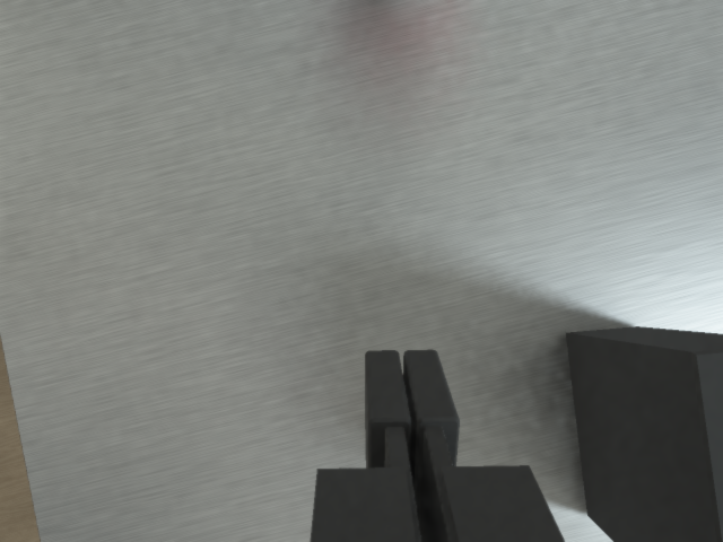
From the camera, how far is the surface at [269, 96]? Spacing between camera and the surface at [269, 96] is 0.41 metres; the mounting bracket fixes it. 0.41 metres
